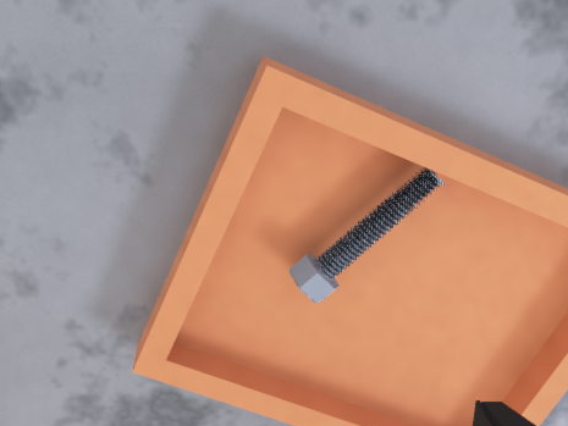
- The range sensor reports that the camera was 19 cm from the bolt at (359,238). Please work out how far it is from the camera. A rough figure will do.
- 19 cm
